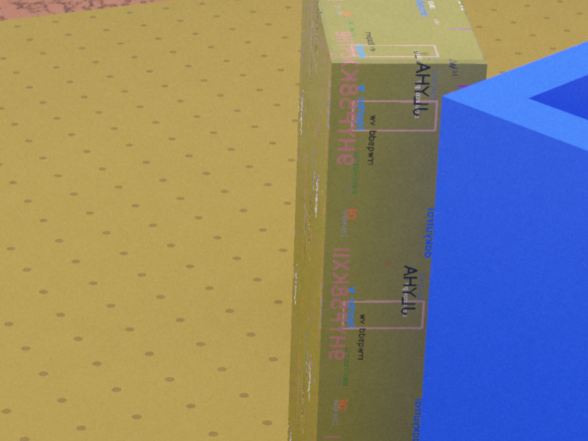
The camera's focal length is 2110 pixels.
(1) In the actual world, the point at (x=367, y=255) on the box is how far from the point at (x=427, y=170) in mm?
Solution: Approximately 27mm.
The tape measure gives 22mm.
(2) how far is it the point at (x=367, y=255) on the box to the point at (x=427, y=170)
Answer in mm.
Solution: I get 22mm.
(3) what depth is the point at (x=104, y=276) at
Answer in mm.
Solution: It's 615mm away.
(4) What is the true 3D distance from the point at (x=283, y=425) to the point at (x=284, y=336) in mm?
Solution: Straight line: 48mm.
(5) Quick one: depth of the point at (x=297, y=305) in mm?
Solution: The depth is 501mm.
